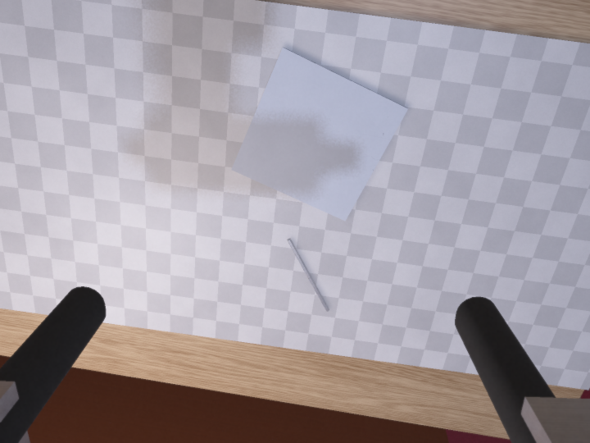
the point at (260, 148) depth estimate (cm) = 36.4
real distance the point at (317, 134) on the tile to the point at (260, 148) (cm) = 4.4
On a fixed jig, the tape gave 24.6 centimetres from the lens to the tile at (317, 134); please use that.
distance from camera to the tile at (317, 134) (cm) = 24.6
